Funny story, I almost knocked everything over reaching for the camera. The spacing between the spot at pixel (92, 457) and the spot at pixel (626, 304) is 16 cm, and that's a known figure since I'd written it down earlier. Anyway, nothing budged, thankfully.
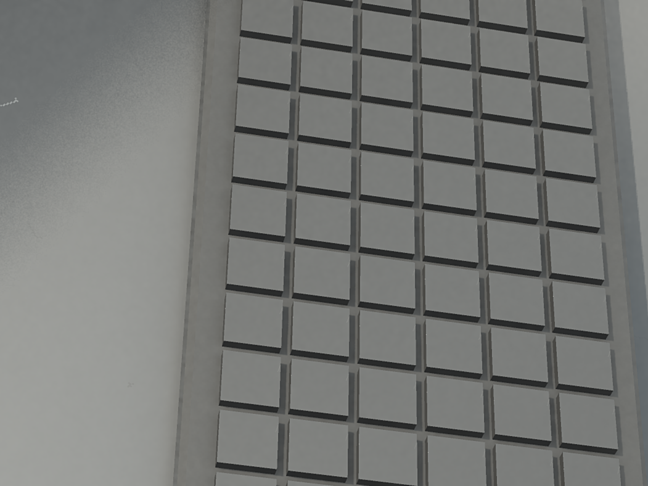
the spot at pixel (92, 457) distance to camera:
52 cm
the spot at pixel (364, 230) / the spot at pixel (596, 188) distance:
8 cm
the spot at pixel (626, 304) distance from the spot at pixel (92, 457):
16 cm
